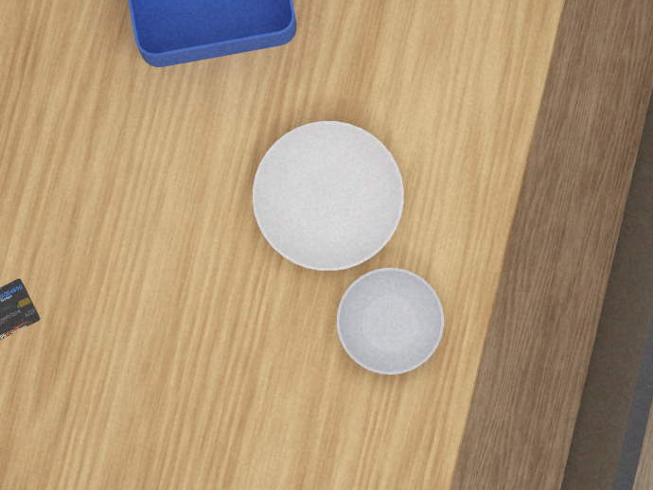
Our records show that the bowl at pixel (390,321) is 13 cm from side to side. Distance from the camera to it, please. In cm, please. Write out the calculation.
Real span = 13.0 cm (given)
Edge pixels: (337, 321), (443, 321)
Span in the image = 443 - 337 = 106 px
Focal length ~ 2930 px
Depth = focal length * real span / span in the image = 2930 * 13.0 / 106 = 359.3 cm
